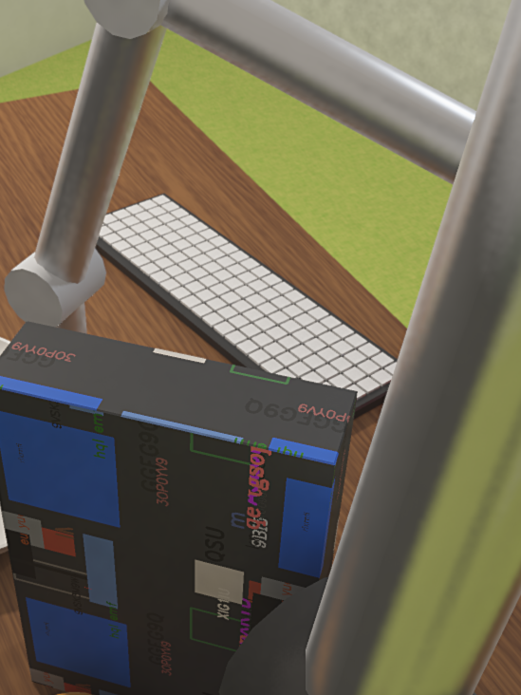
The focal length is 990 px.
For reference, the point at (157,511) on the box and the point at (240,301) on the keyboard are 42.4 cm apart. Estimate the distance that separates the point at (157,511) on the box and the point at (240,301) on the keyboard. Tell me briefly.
42.4 cm
